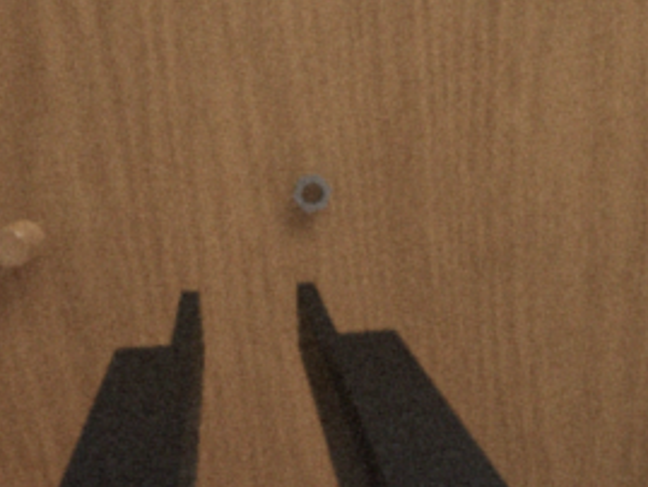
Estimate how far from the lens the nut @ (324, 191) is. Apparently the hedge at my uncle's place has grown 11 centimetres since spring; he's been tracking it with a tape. 26.7 centimetres
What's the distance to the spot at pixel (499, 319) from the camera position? 30.5 centimetres
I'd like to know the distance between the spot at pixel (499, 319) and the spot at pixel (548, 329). 2.6 centimetres
